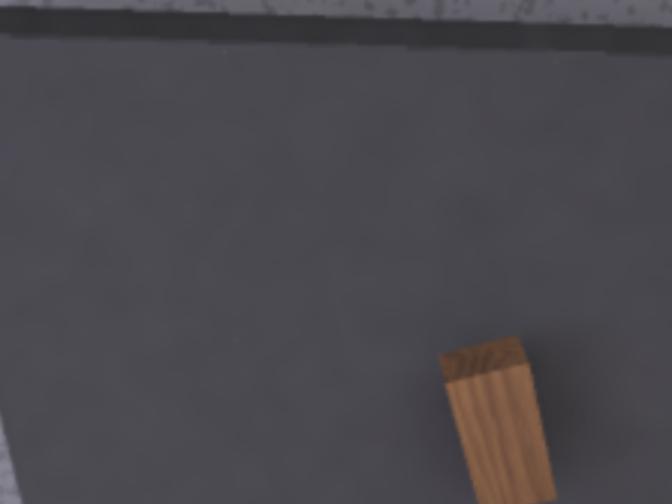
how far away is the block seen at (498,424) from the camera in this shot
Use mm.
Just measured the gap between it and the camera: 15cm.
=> 150 millimetres.
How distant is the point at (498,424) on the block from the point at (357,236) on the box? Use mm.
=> 48 millimetres.
